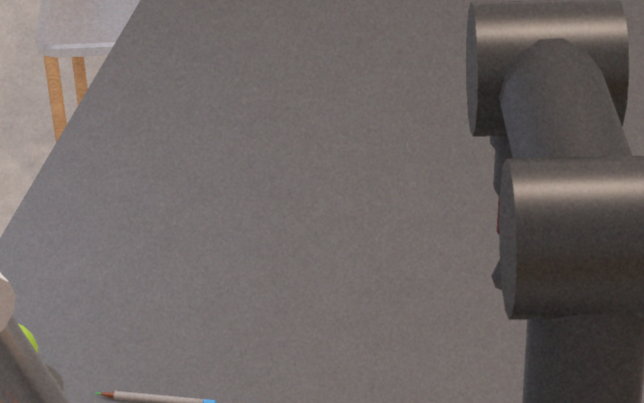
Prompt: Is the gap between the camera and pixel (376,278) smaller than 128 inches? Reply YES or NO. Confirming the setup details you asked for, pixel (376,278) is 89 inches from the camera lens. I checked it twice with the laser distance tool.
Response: YES

